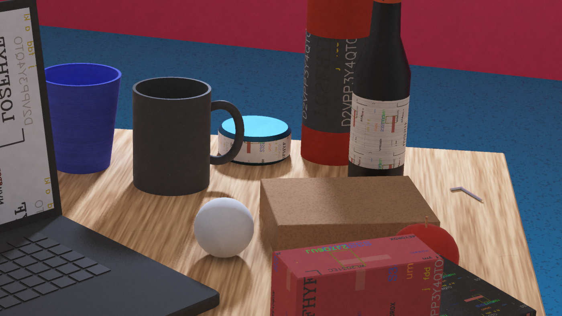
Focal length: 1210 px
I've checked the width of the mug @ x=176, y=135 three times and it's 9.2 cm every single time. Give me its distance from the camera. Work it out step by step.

True size ≈ 9.2 cm (as stated)
Edges: (133, 136), (243, 136)
Apparent size = 243 - 133 = 110 px
Depth = focal length * true size / apparent size = 1210 * 9.2 / 110 = 101.2 cm
